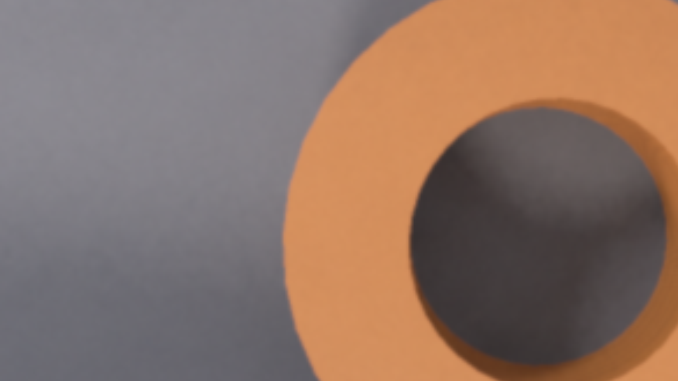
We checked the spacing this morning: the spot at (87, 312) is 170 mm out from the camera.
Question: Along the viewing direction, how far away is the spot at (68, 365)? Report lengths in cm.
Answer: About 17cm

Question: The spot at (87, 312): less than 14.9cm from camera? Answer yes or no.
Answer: No

